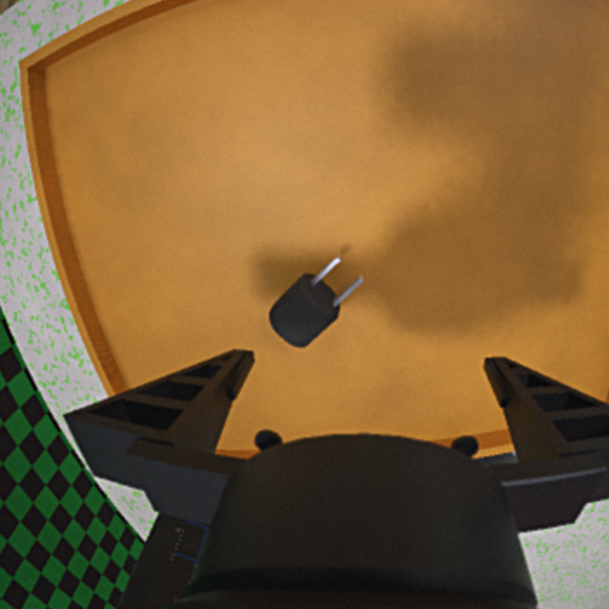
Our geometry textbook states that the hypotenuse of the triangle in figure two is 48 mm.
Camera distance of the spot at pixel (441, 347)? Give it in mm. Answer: 179 mm
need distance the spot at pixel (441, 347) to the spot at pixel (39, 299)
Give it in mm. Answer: 248 mm
